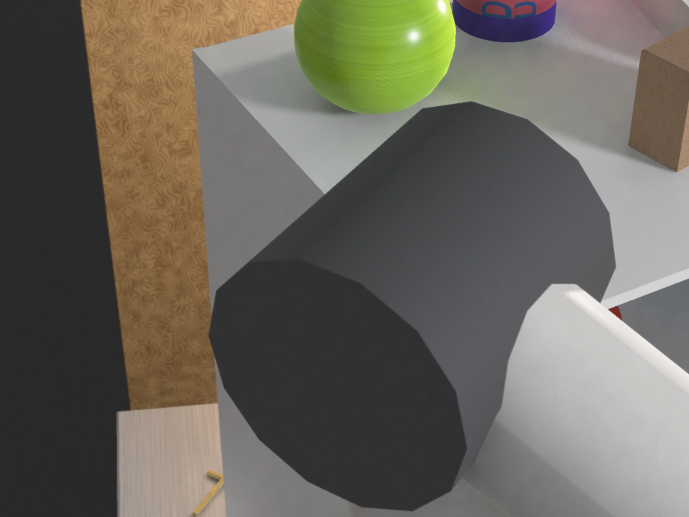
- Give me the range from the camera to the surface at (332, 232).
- About 489mm.
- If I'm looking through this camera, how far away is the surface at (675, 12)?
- About 824mm.
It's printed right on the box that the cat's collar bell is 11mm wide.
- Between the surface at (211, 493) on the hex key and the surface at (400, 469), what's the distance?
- About 678mm.
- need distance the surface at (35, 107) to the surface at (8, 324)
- About 639mm.
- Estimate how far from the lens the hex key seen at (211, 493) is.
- About 1165mm.
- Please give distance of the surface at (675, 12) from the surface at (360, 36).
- About 199mm.
